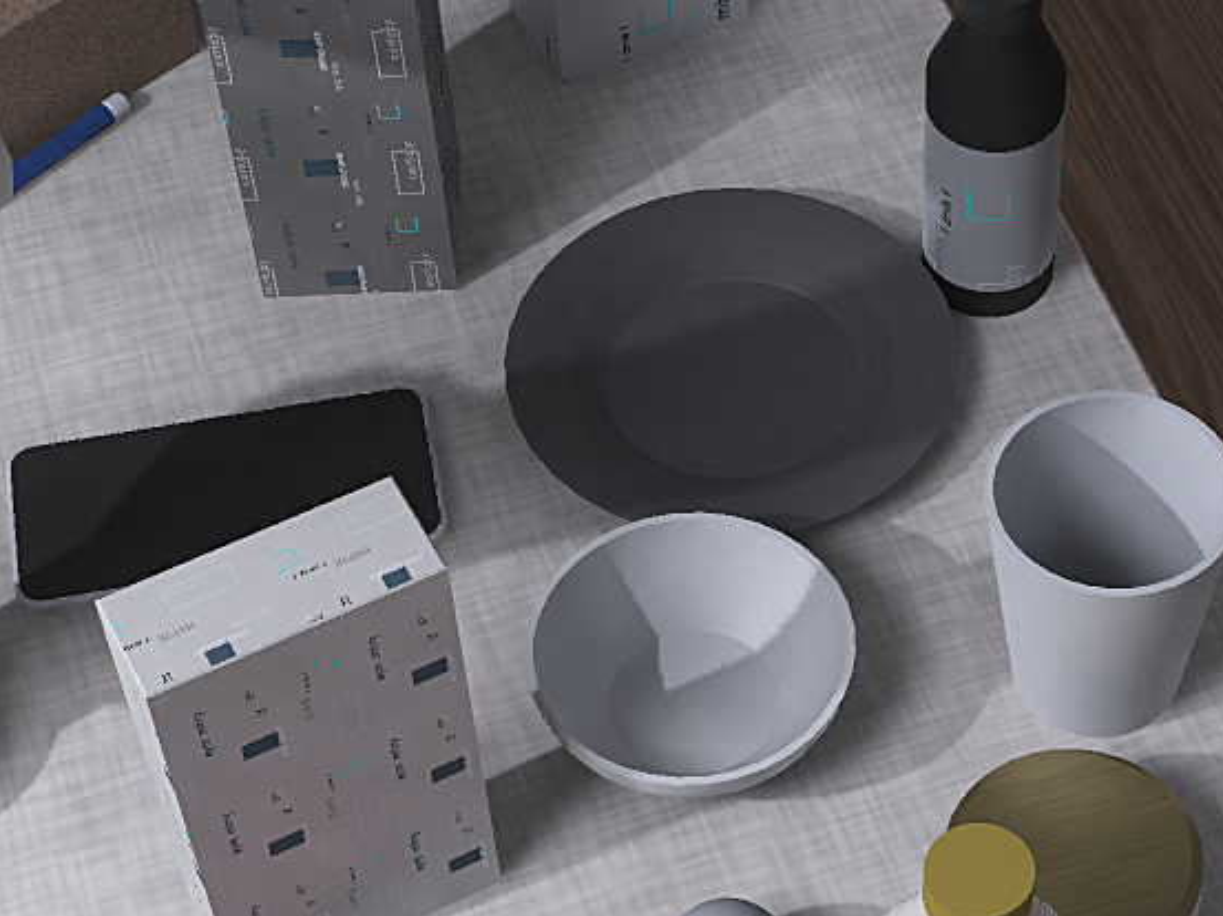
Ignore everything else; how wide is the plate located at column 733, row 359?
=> ~16.5 cm
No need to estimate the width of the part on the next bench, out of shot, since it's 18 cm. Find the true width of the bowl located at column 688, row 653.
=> ~11 cm
